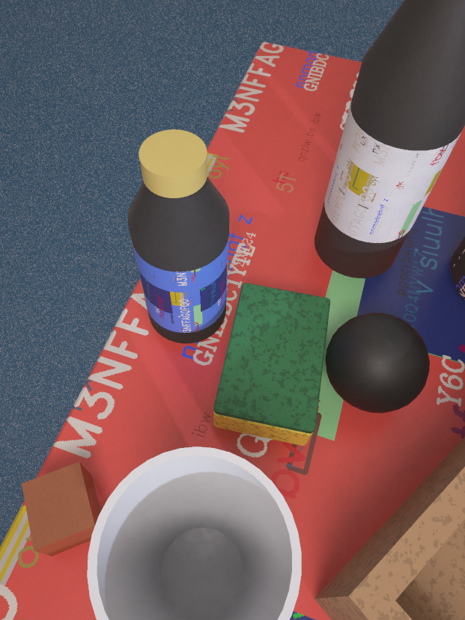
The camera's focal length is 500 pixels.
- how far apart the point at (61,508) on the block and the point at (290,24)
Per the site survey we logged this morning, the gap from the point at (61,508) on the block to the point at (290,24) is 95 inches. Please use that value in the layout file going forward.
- 95 inches
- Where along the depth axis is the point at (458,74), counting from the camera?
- About 11 inches
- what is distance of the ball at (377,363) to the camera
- About 13 inches
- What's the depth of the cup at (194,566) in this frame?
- About 13 inches
